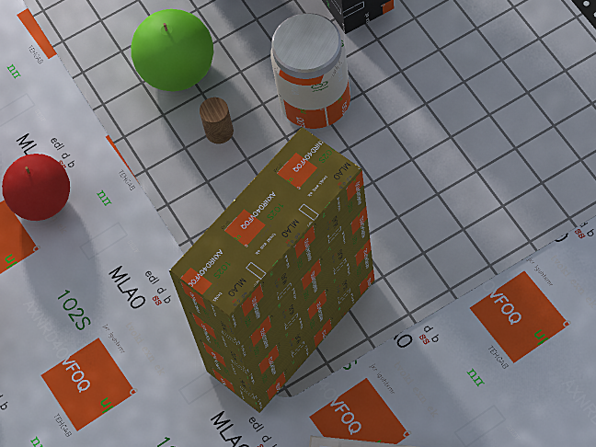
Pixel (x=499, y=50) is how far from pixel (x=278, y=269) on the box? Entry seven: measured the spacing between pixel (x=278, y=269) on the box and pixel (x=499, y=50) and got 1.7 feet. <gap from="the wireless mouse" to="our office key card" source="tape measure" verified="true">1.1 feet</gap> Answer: No need to estimate: it's 1.7 feet.
